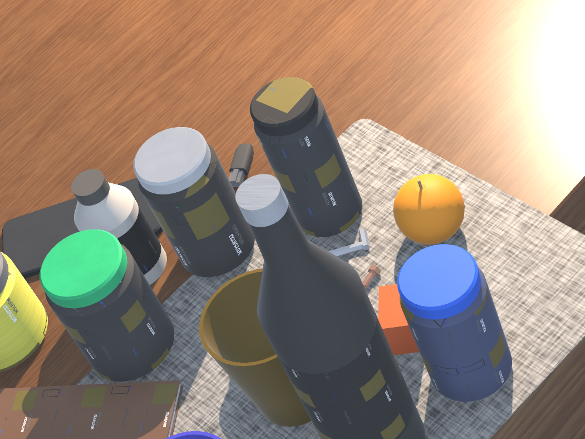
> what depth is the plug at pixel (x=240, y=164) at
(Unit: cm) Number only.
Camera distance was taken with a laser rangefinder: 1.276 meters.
127.6
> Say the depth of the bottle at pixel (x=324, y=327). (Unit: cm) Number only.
92.8
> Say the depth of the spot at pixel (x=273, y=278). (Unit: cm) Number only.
91.8
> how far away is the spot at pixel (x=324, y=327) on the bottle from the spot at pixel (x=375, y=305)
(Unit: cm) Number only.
22.7
